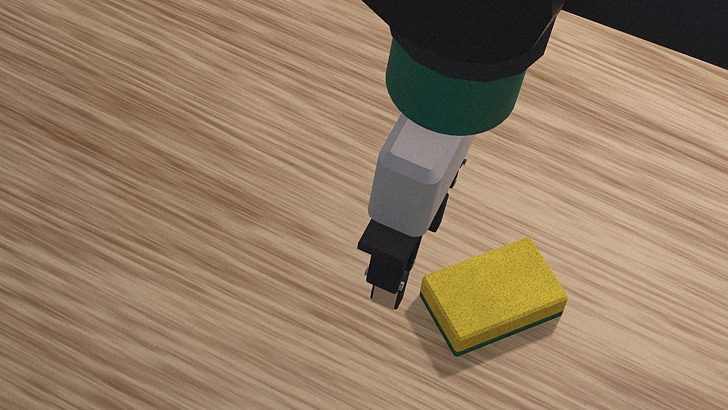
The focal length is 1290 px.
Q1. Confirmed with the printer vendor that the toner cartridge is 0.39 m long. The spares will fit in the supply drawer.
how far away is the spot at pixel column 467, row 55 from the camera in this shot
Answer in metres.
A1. 0.476 m.

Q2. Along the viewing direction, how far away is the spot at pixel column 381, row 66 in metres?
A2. 1.092 m.

